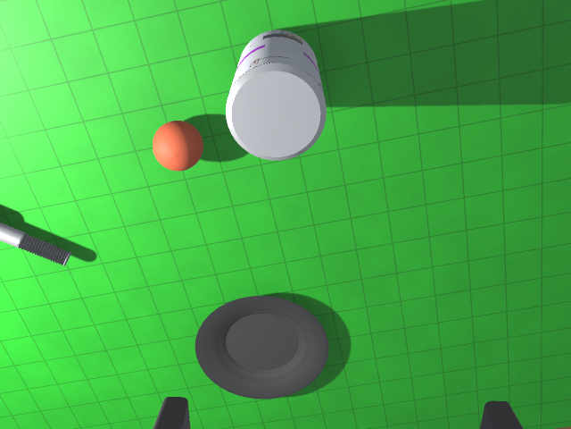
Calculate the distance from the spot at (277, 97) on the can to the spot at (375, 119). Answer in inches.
6.2 inches
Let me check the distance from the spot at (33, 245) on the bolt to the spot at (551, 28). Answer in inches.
19.4 inches
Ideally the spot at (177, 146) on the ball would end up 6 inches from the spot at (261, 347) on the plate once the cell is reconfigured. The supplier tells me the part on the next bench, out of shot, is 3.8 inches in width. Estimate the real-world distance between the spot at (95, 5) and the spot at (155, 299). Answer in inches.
11.4 inches
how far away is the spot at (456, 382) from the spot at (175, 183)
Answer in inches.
15.2 inches
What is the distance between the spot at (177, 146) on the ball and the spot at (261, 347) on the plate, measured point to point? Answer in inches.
10.1 inches
